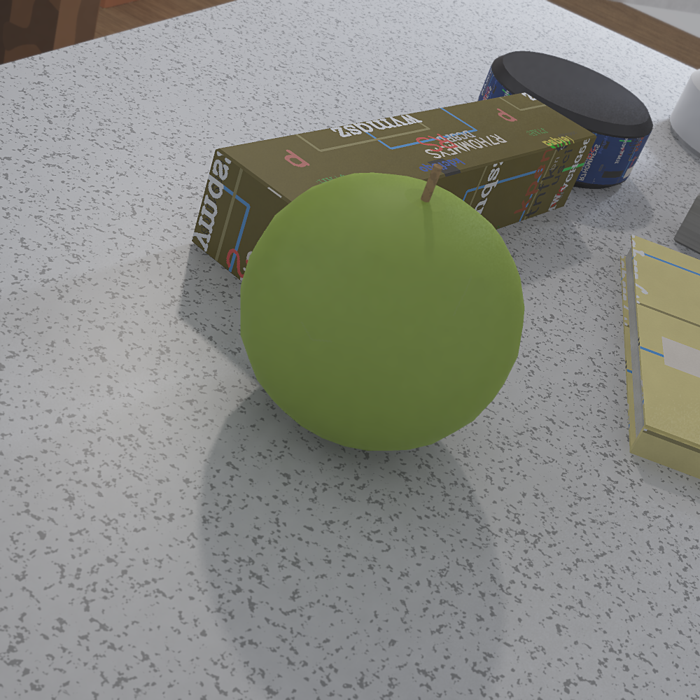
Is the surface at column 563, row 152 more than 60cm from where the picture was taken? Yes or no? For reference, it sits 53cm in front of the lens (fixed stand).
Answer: No.
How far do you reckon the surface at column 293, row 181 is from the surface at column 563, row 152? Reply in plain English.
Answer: It comes to 18cm.
